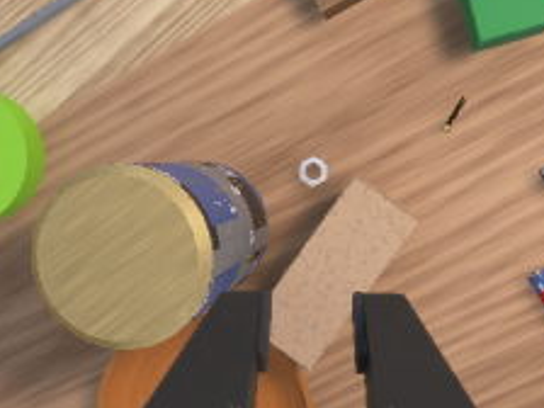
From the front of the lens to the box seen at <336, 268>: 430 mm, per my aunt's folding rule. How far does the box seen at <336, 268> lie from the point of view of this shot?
430 mm
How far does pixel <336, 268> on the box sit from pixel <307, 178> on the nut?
74 mm
